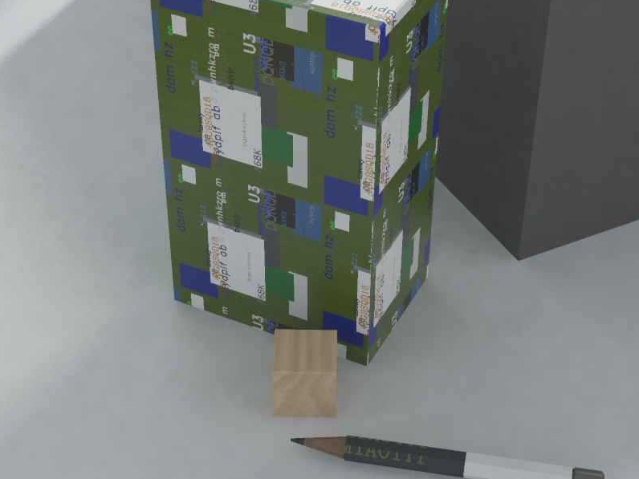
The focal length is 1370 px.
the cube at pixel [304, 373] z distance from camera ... 525 mm
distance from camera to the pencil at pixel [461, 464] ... 511 mm
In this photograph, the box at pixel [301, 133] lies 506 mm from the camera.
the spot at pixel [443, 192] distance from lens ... 657 mm
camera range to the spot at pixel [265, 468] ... 519 mm
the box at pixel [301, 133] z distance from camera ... 506 mm
